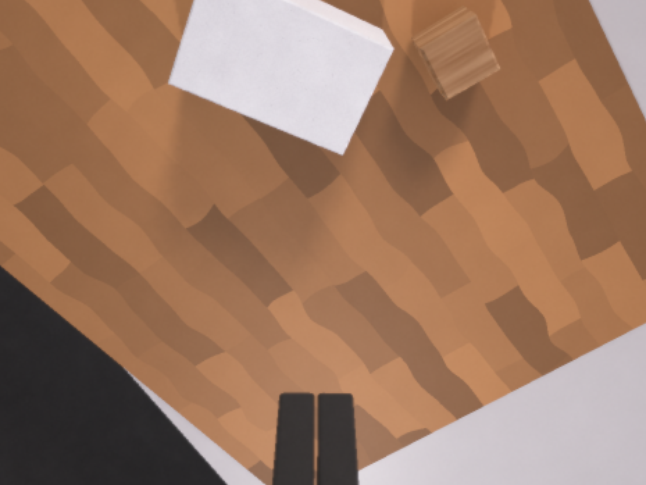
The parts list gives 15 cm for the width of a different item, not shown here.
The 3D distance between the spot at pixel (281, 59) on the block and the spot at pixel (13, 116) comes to 14.1 cm.
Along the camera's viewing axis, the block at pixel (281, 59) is 23.4 cm out.
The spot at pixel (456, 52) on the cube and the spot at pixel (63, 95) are 18 cm apart.
